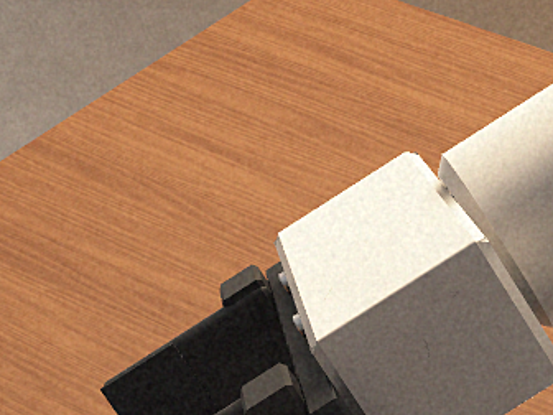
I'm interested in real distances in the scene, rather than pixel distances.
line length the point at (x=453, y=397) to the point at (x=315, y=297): 37 mm
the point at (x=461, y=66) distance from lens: 1232 mm
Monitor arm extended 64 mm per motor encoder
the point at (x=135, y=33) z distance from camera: 2738 mm
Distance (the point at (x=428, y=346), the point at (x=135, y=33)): 2406 mm
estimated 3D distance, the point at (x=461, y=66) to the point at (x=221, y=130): 169 mm
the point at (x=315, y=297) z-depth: 381 mm
